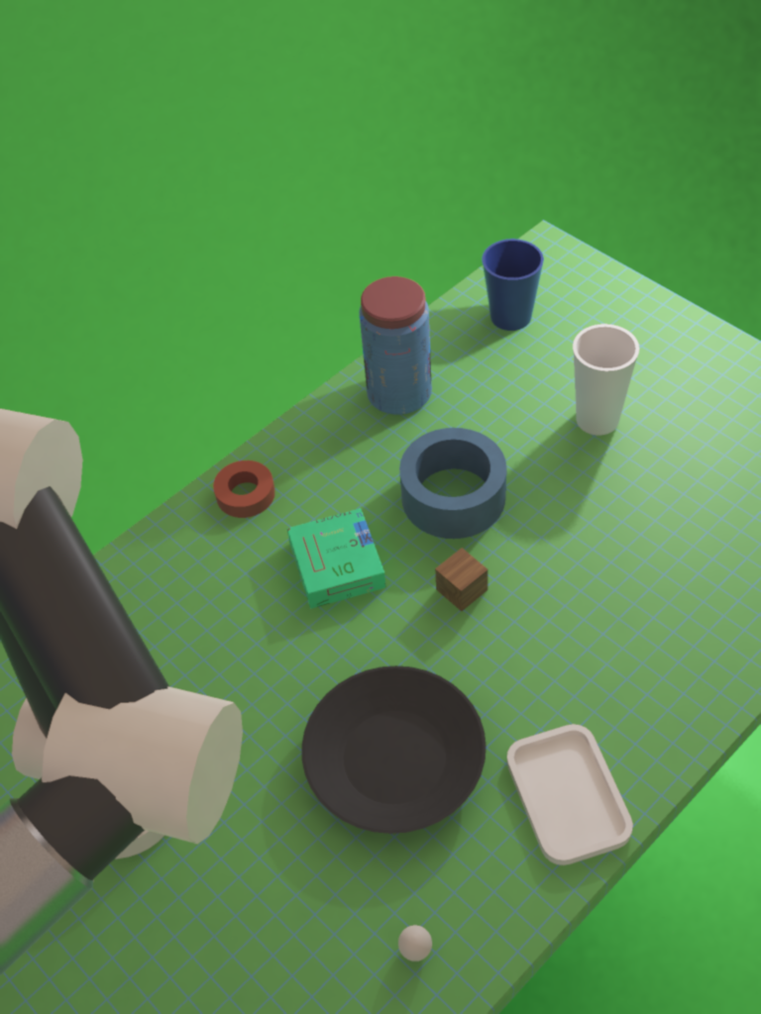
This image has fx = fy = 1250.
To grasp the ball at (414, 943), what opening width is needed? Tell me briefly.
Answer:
Around 2.6 cm across.
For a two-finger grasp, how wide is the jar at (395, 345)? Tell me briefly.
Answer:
Just about 7 cm.
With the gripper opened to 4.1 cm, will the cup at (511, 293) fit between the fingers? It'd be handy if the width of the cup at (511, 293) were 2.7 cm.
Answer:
Nope.
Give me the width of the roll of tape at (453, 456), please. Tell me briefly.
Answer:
Probably around 10.5 cm.
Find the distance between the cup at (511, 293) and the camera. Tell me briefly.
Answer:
139.2 cm.
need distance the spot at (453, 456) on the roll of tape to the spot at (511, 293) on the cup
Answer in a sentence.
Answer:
They're about 21.4 cm apart.
